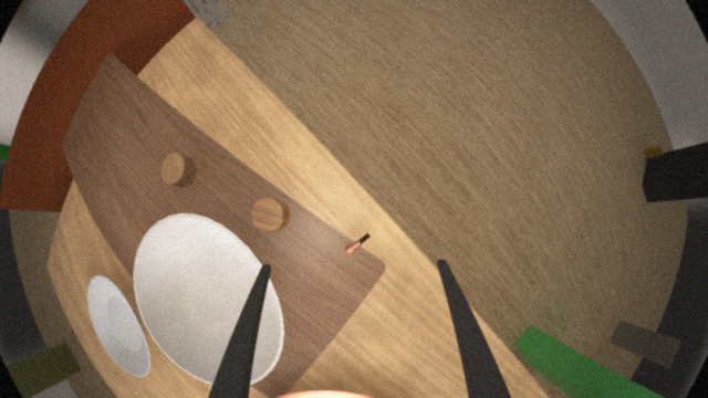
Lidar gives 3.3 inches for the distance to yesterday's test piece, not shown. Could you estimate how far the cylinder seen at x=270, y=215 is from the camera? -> Approx. 7.4 inches.
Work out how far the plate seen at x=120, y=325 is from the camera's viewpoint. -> Approx. 7.5 inches.
